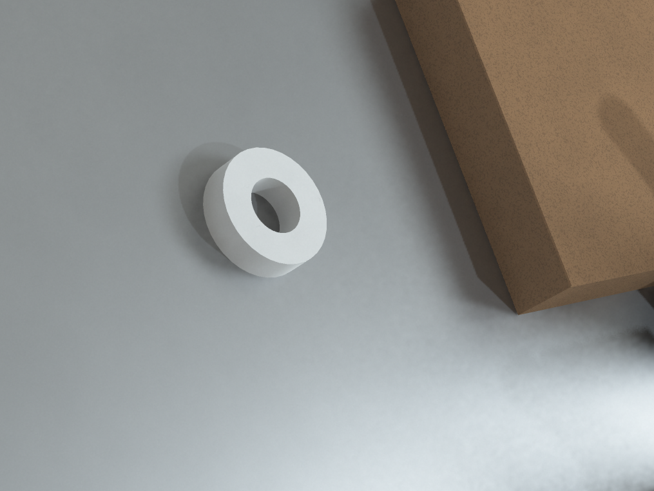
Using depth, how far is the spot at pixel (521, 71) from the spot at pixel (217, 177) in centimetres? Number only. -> 23
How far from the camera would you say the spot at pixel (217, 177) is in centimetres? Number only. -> 101.3
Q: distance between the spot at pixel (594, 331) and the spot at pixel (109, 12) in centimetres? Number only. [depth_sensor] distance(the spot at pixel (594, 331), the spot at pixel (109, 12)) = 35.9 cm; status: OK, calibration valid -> 35.9
